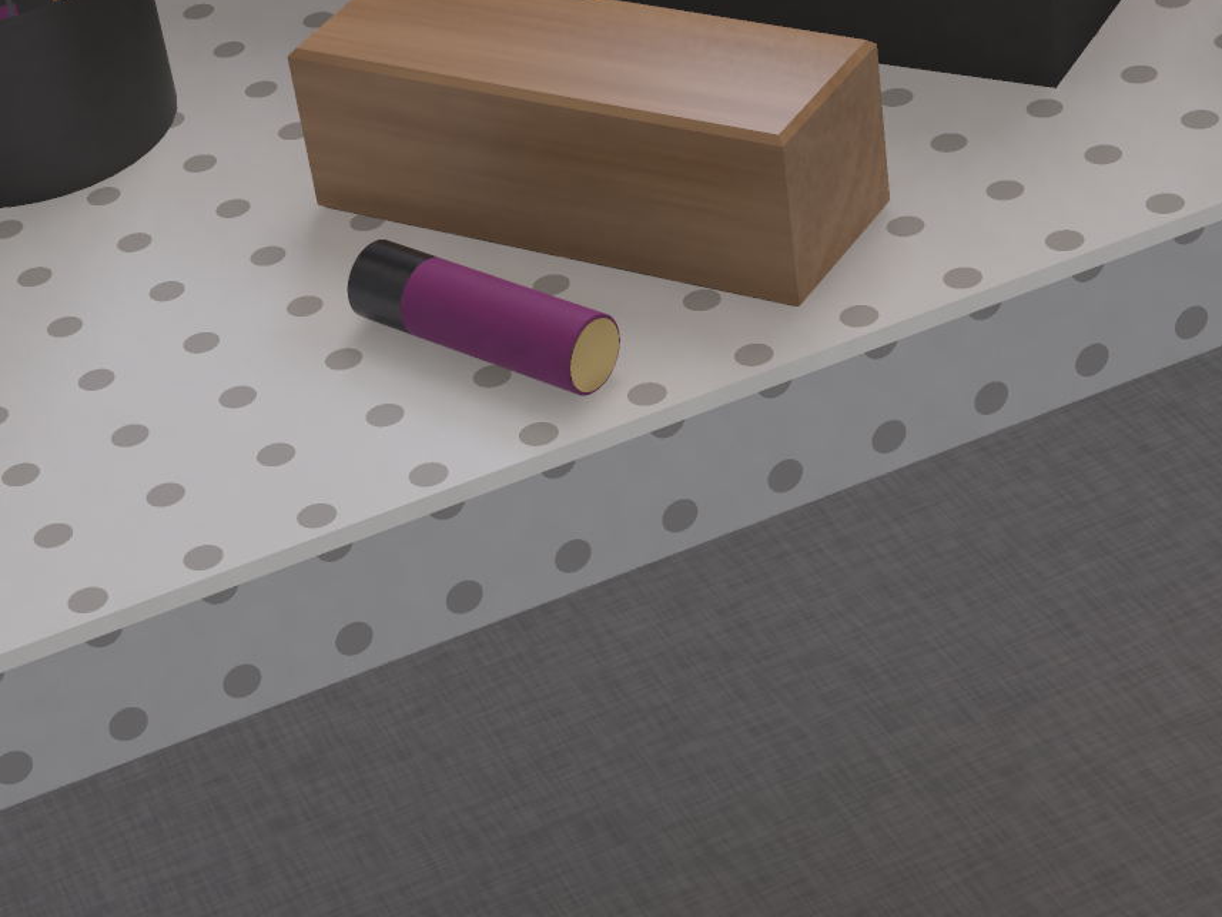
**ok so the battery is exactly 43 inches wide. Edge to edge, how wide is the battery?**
Roughly 0.5 inches. The 43 inches figure must have the wrong number or unit.

